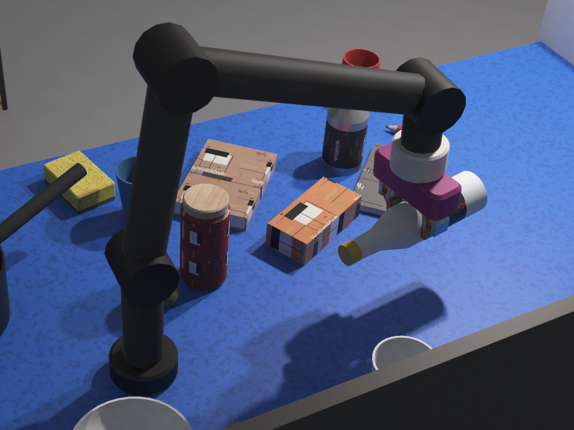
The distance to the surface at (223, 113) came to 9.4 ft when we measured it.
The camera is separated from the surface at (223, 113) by 9.4 ft.
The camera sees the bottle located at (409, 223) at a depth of 4.3 ft.
